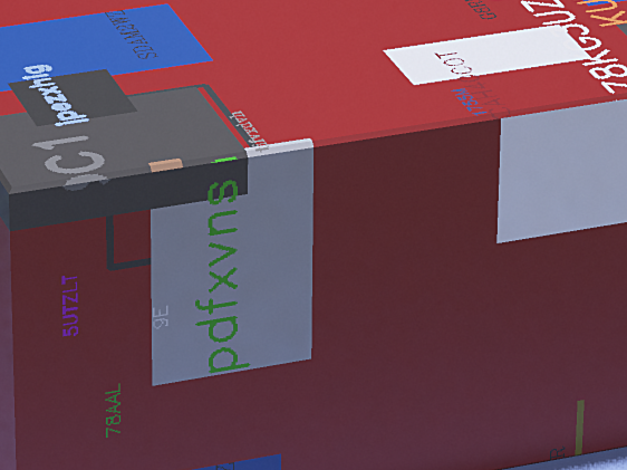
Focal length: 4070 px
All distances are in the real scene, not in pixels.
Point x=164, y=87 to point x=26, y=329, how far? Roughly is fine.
5 centimeters
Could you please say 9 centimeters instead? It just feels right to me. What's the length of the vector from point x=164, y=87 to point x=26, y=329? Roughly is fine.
5 centimeters
